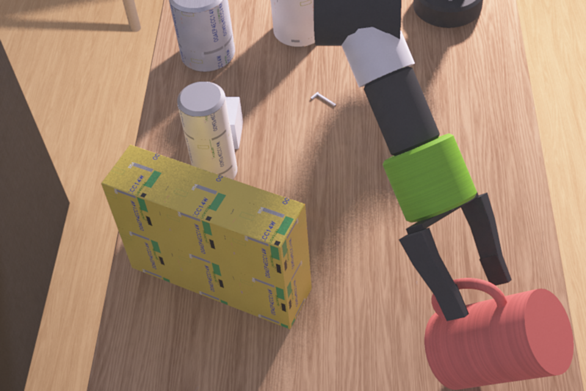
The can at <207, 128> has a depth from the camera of 97.4 centimetres.
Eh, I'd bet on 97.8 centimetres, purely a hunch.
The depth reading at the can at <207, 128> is 97.4 centimetres.
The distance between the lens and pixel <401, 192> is 81.7 centimetres.
